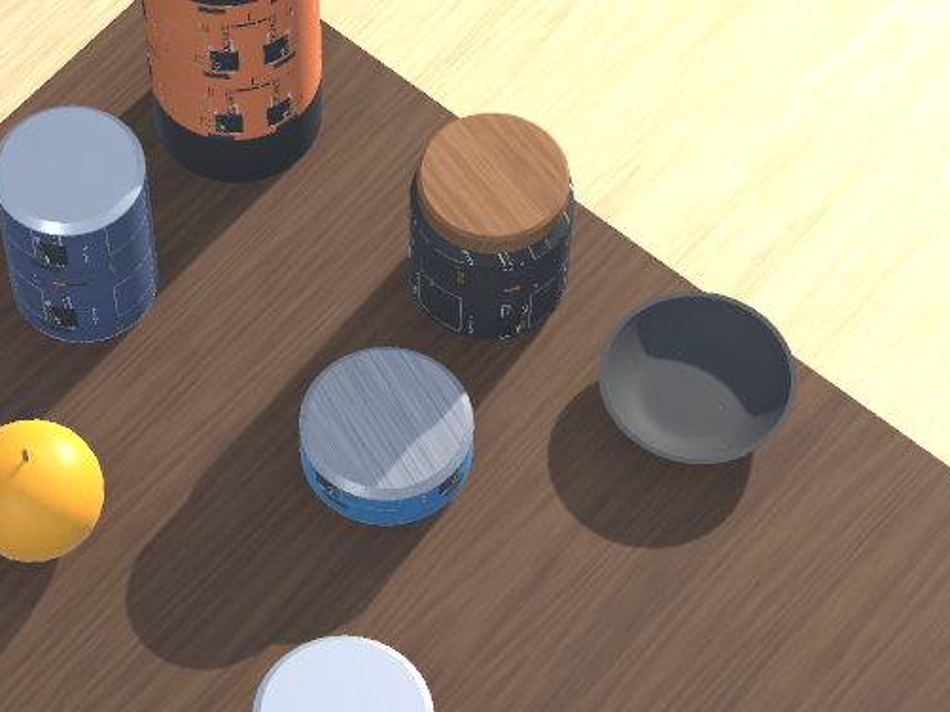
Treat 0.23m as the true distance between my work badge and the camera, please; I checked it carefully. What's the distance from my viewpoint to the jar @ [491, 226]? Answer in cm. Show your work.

Physical size ≈ 7.8 cm
Endpoints: (409, 221), (569, 231)
Size in the image = √((569 - 409)² + (231 - 221)²) = 160 px
Focal length ≈ 3370 px
Depth = focal length · physical size / size in the image = 3370 · 7.8 / 160 = 164.3 cm
